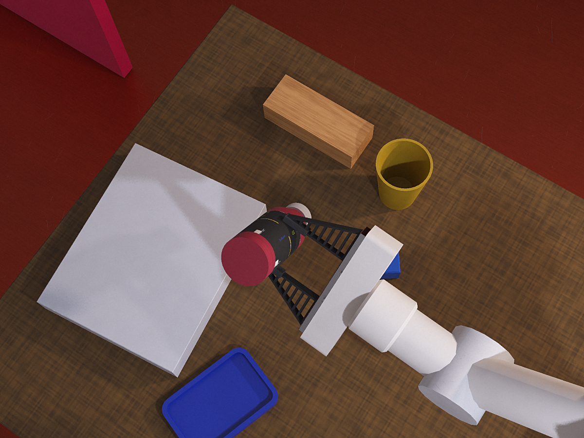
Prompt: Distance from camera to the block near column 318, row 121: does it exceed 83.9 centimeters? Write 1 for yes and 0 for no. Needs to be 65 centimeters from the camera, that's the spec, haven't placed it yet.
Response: 1

